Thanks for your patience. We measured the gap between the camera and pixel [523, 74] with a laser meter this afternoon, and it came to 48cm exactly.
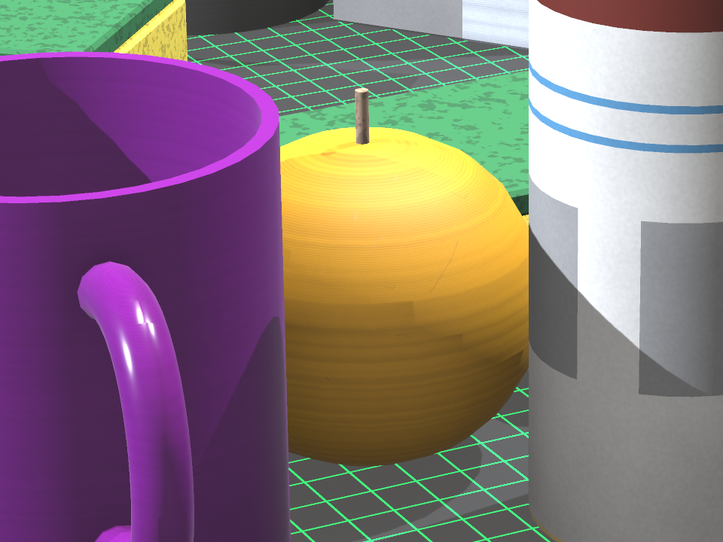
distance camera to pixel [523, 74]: 48cm
